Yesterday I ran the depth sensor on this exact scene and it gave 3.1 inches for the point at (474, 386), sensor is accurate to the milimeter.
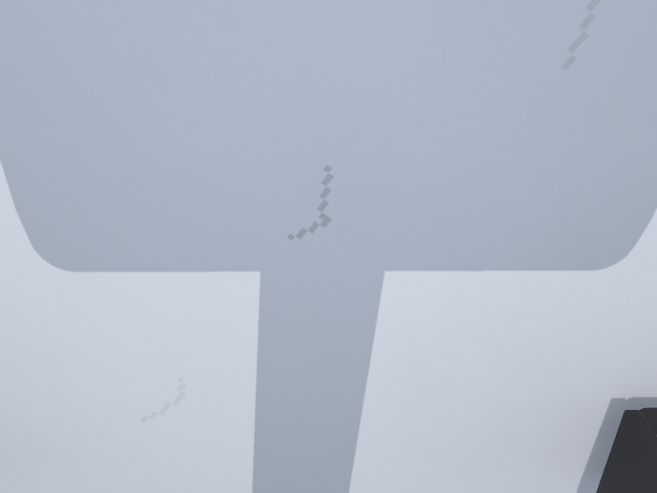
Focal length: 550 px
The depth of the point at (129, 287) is 2.7 inches.
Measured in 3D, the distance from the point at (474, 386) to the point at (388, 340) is 0.6 inches.
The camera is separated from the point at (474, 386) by 3.1 inches.
